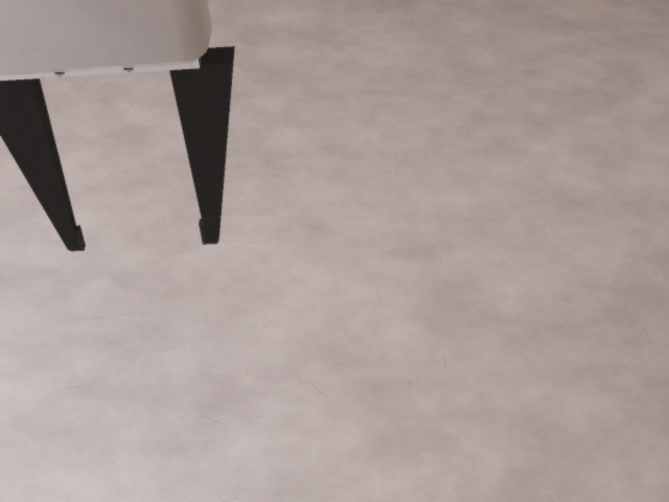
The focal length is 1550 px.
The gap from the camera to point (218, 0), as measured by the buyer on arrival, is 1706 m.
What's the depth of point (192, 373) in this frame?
Roughly 1084 millimeters.
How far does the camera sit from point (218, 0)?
That 1706 m doesn't fit this picture. I'd estimate 1706 millimeters.
